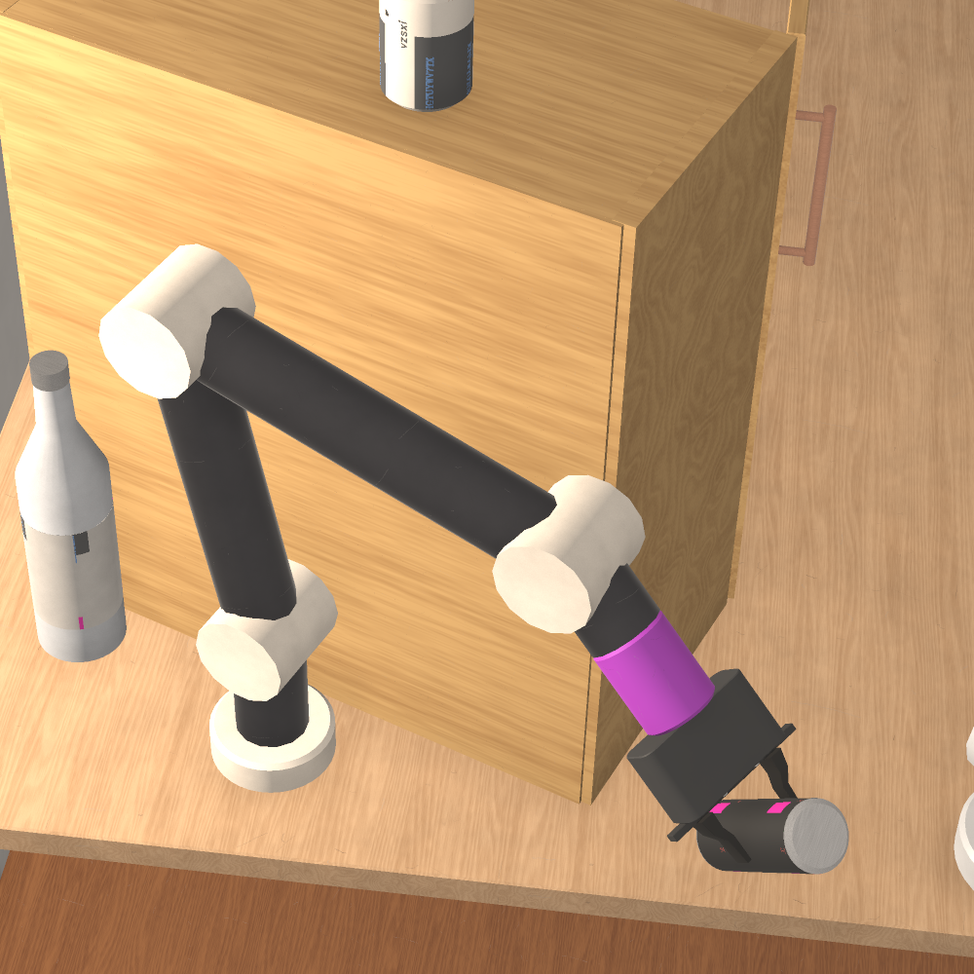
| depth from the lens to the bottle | 2.03 metres |
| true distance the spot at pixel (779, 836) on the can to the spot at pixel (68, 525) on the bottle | 0.64 metres |
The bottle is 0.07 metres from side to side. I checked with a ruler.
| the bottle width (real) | 0.07 metres |
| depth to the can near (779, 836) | 1.64 metres |
